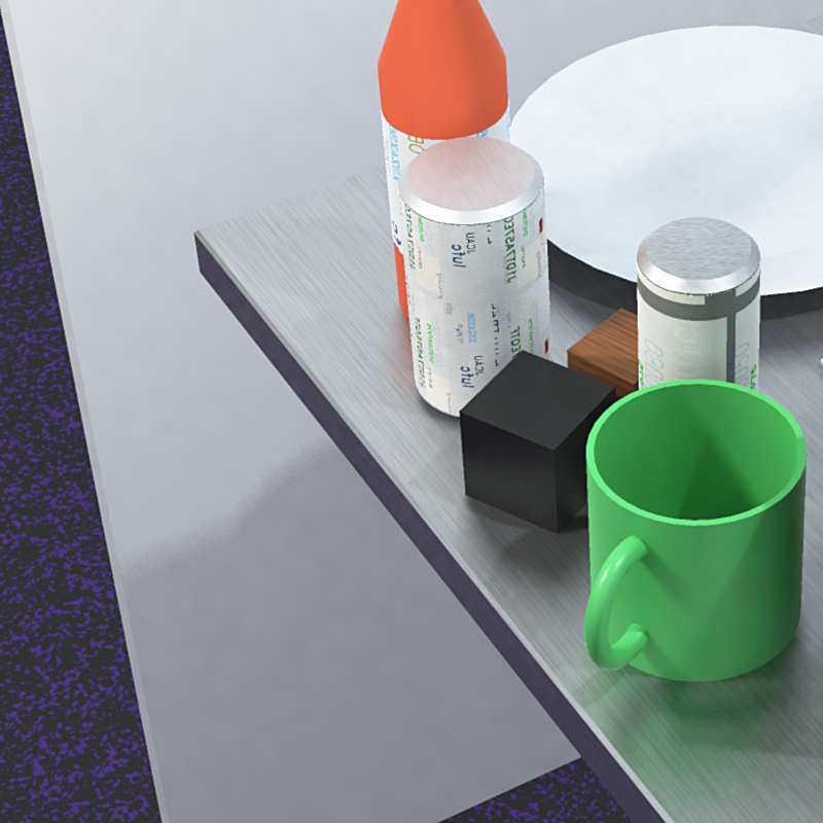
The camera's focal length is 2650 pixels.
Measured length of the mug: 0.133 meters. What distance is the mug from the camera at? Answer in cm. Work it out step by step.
Actual span: about 13.3 cm (given)
Edges: (693, 681), (697, 380)
Span in pixels = sqrt((697 - 693)^2 + (681 - 380)^2) = 301 px
Distance = focal length * actual span / span in pixels = 2650 * 13.3 / 301 = 117.1 cm
